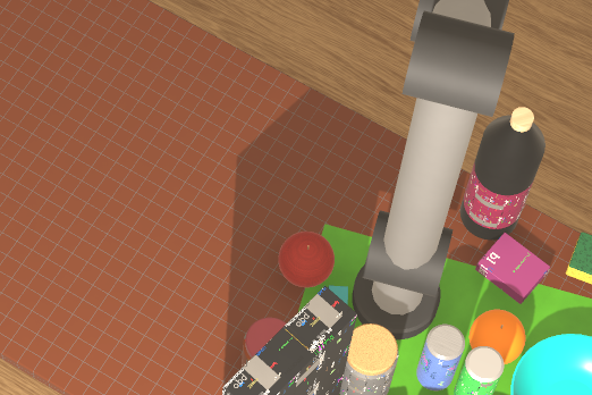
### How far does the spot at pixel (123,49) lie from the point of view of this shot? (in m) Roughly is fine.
roughly 2.9 m

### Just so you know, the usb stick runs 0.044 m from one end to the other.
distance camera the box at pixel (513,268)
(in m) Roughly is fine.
roughly 2.8 m

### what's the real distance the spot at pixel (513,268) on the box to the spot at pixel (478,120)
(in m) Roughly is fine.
roughly 1.1 m

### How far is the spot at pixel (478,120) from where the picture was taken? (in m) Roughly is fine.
roughly 3.8 m

